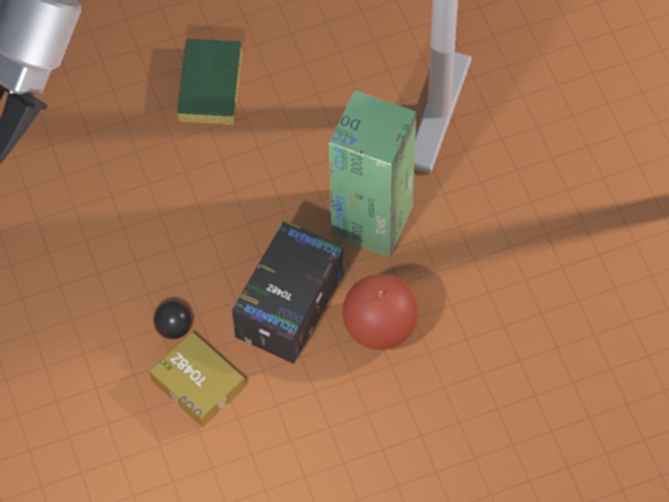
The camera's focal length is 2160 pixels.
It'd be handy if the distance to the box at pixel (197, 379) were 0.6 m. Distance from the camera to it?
2.32 m

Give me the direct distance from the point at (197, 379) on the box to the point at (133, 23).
0.48 m

